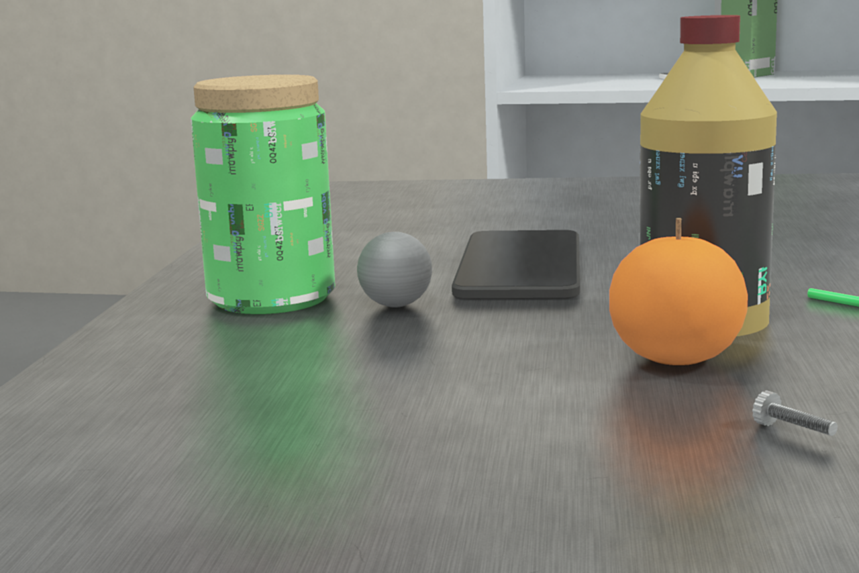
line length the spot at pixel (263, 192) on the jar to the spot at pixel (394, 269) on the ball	86 millimetres
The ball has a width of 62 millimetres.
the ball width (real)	62 millimetres
